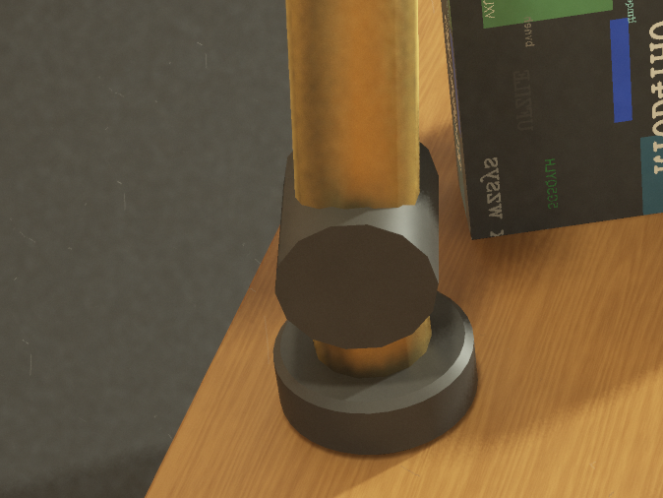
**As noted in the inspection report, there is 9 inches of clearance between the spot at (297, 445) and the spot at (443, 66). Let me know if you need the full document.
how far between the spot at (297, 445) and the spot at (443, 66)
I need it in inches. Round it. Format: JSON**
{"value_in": 9}

